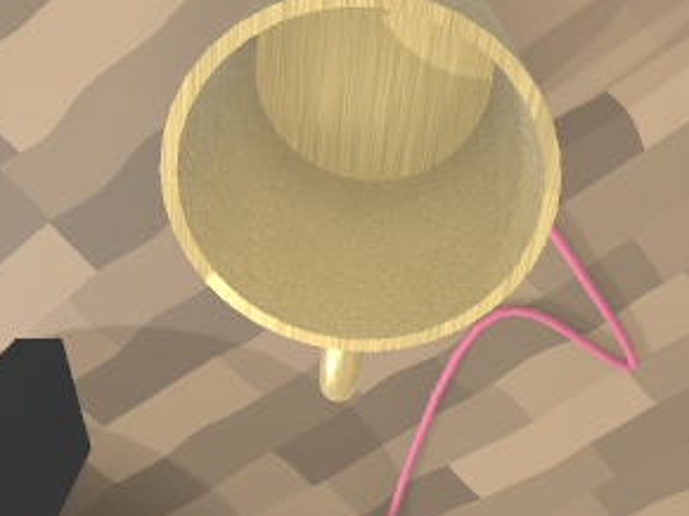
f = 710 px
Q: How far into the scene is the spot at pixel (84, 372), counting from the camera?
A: ~268 millimeters
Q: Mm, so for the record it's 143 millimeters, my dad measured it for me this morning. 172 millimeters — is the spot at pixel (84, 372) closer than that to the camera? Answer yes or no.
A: yes
